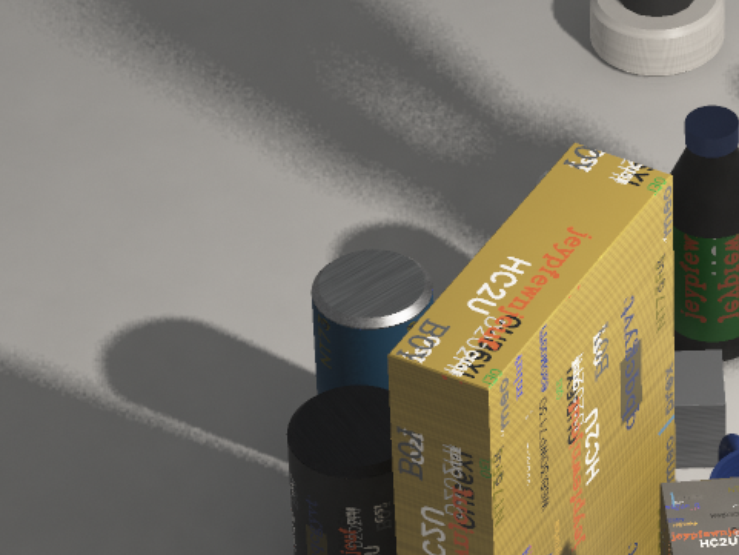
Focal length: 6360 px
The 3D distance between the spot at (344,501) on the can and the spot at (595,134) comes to 45 cm.
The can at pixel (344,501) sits 336 cm from the camera.
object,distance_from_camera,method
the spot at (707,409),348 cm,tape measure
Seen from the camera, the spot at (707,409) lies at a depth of 348 cm.
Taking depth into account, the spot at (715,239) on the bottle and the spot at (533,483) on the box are 37 cm apart.
